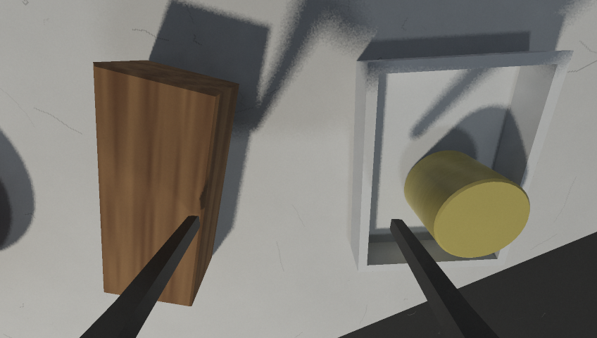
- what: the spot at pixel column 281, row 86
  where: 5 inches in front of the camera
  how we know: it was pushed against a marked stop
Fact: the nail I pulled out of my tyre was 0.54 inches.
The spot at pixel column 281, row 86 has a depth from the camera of 5 inches.
